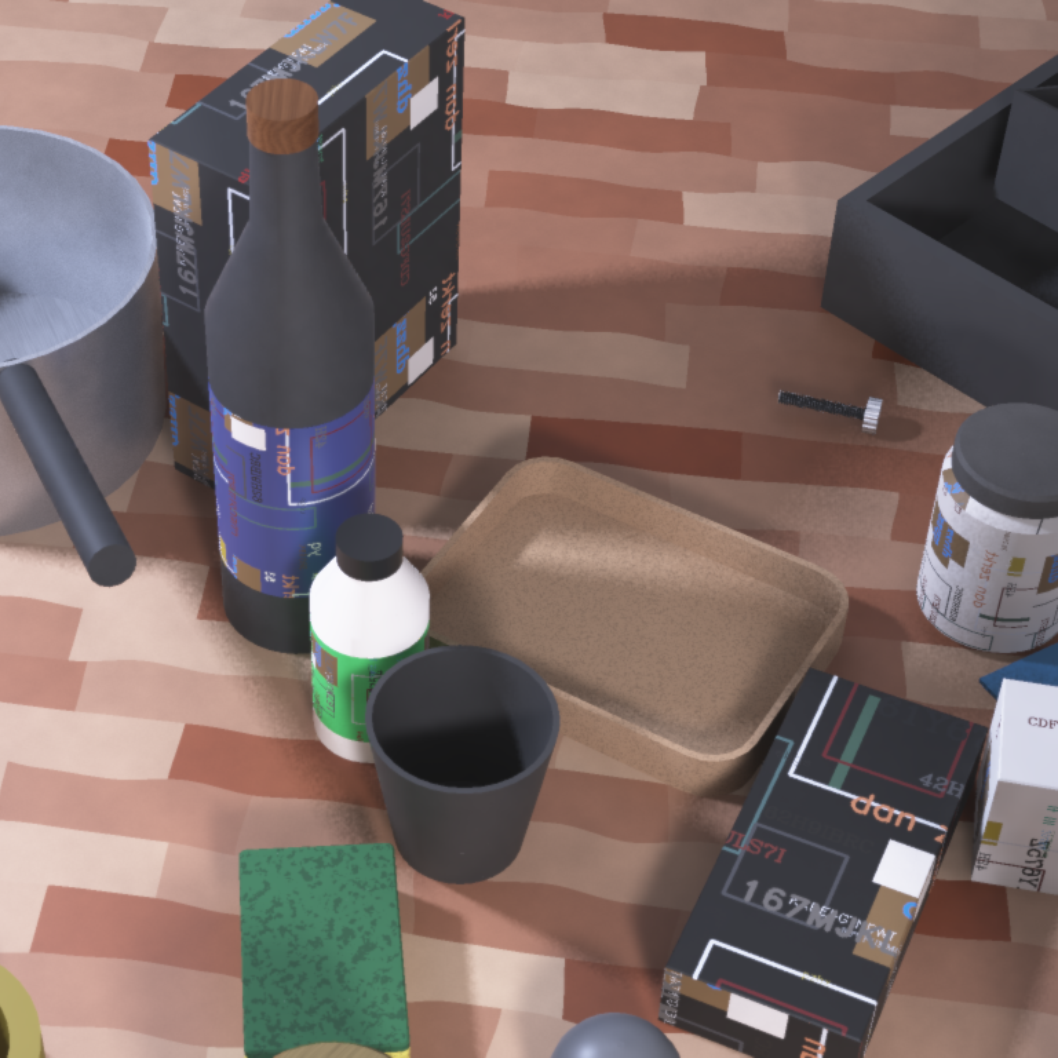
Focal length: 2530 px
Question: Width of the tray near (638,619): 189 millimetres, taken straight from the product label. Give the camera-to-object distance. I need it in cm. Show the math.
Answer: True span = 18.9 cm (from the question)
Edges: (451, 537), (792, 698)
Span in pixels = sqrt((792 - 451)^2 + (698 - 537)^2) = 377 px
Distance = focal length * true span / span in pixels = 2530 * 18.9 / 377 = 126.8 cm
